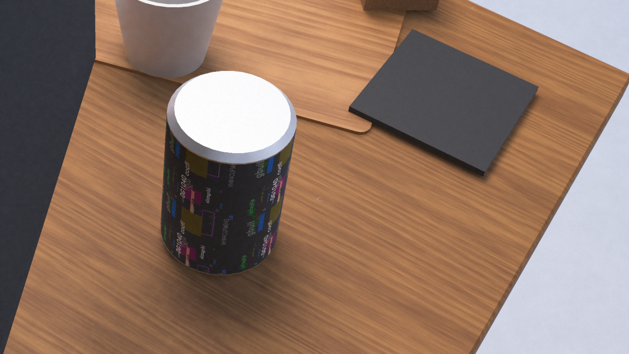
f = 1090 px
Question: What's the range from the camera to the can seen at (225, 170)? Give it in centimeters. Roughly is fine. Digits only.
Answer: 60

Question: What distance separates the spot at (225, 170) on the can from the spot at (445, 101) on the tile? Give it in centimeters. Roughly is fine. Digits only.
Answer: 25

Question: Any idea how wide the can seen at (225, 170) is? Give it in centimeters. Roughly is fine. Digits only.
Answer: 7

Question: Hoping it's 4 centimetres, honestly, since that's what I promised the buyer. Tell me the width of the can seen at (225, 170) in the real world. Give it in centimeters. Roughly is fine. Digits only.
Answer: 7

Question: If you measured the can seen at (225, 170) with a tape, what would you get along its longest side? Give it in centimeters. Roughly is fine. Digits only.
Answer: 13

